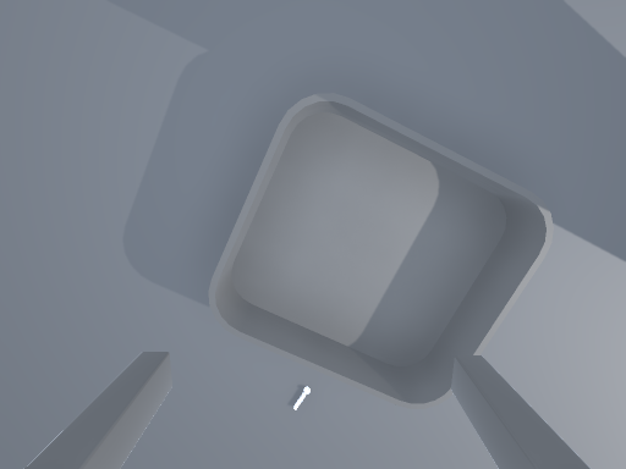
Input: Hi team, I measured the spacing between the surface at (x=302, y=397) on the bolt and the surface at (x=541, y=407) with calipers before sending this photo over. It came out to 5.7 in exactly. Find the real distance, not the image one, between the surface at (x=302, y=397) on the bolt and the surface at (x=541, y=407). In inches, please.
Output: 5.7 in.
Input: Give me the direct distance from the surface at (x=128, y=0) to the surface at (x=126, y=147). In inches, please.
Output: 2.6 in.
